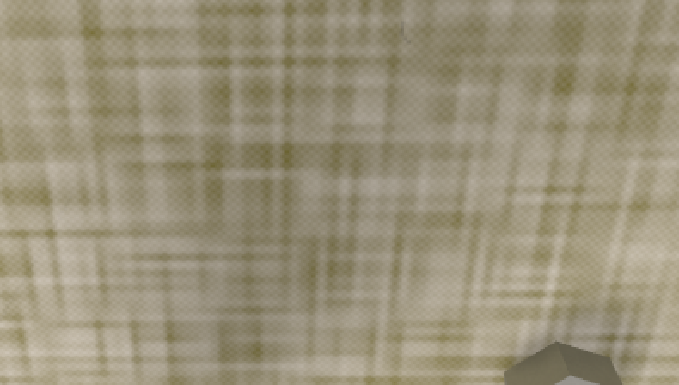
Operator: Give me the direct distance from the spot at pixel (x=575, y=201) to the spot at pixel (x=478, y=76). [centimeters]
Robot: 2.4 centimetres
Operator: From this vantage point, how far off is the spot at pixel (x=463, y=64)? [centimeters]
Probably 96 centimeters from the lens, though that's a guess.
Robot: 13.1 centimetres
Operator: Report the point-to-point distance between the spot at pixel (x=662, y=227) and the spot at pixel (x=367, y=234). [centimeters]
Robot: 4.1 centimetres
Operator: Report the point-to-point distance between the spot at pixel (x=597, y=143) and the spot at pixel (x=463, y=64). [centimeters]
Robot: 2.2 centimetres
